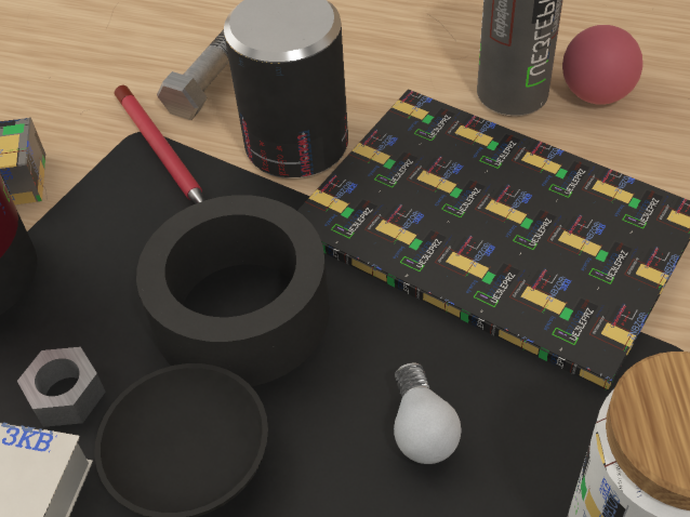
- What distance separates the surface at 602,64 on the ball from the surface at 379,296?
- about 23.2 cm
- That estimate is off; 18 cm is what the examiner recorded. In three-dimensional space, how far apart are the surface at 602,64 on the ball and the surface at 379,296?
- 18 cm
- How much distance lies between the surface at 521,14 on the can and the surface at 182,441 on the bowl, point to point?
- about 26.6 cm
